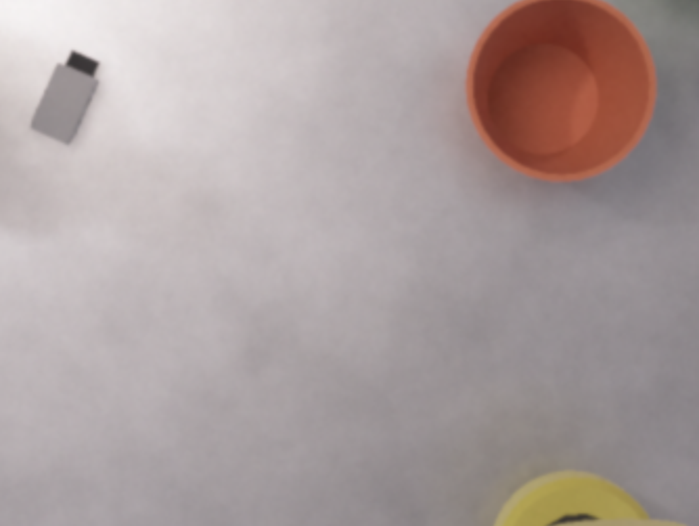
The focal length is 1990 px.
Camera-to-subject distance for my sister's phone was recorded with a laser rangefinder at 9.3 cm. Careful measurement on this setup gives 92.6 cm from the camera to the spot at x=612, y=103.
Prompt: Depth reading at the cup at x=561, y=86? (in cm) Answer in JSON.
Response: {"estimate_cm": 94.8}

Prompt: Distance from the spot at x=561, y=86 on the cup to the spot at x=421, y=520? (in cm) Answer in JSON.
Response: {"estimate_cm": 21.7}

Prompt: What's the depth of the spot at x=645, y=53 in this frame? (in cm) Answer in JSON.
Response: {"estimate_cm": 87.5}

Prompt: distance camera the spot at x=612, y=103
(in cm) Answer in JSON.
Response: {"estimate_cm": 92.6}

